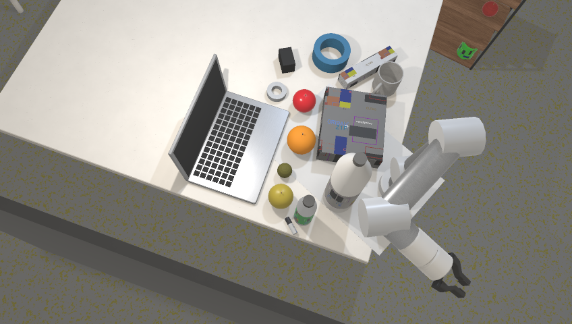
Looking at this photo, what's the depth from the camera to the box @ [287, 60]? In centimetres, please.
146.6 cm
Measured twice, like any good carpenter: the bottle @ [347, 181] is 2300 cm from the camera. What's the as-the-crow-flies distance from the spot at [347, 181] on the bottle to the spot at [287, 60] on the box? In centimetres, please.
50.9 cm
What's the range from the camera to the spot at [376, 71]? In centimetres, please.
151.4 cm
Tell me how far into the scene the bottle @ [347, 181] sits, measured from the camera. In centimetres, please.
2300 cm can't be right. It looks like about 113.1 cm.
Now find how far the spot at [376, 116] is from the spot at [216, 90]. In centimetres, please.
46.7 cm
